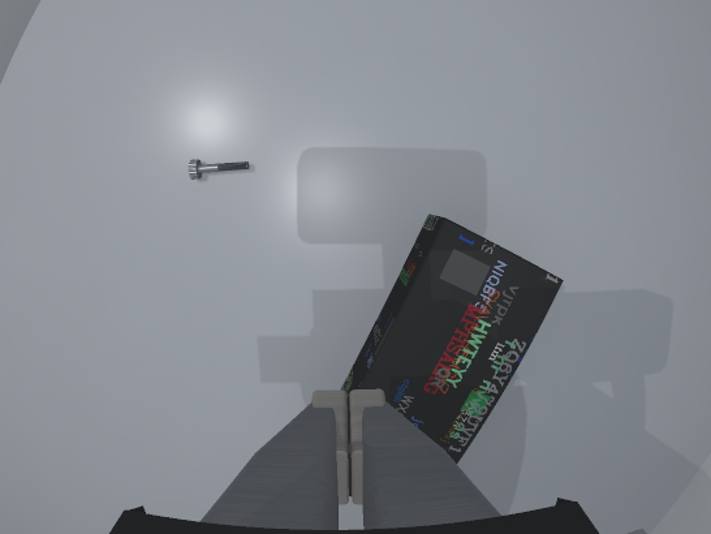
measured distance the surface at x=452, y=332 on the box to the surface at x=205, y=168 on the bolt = 5.3in.
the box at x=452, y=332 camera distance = 6.8in.
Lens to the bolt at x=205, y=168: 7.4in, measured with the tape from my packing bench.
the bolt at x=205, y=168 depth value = 7.4in.
